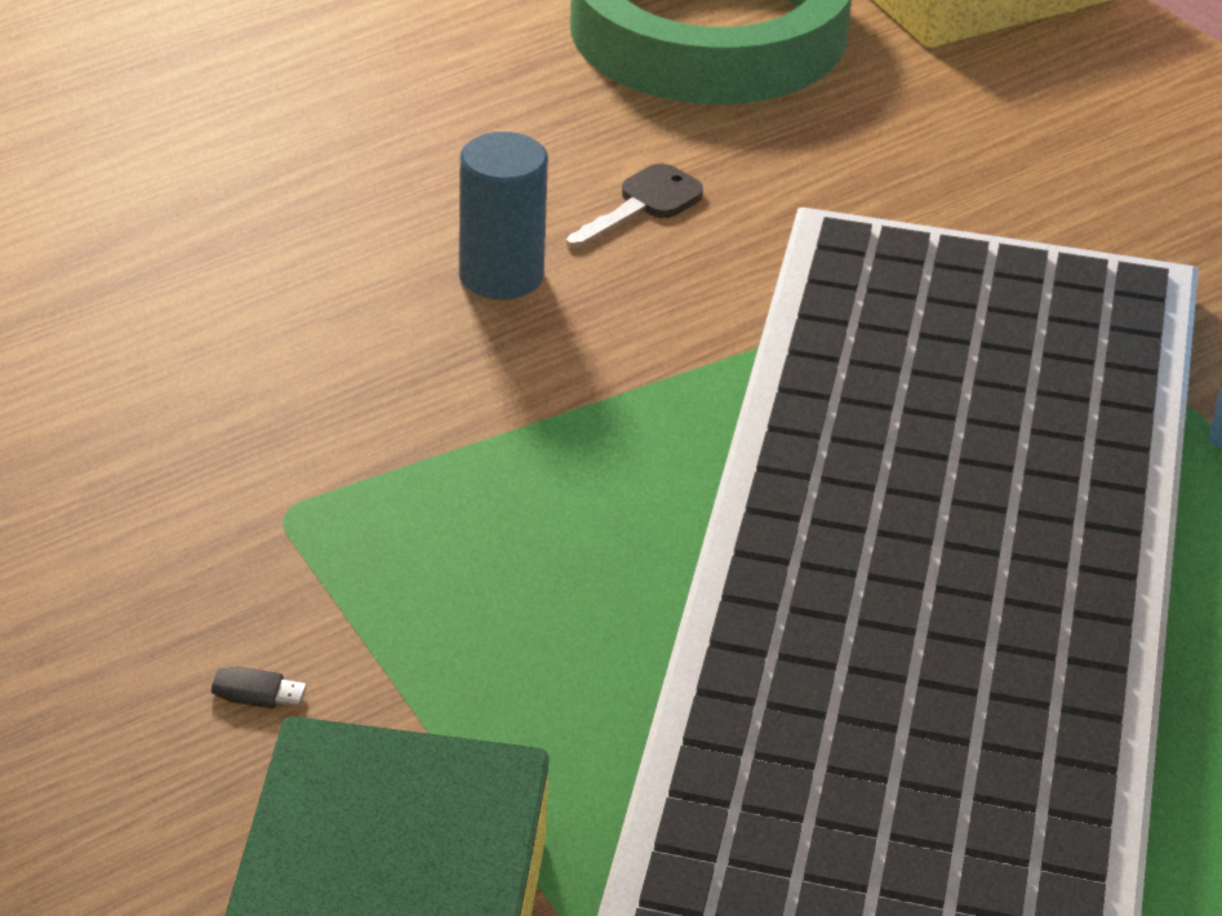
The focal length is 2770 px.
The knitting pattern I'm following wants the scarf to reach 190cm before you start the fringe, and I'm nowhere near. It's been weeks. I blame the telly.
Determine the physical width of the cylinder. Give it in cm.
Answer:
approx. 2.7cm
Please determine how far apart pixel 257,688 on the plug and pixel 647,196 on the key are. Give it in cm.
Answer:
approx. 26.6cm
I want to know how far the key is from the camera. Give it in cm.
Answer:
approx. 94.2cm
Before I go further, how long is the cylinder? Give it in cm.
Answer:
approx. 5.4cm
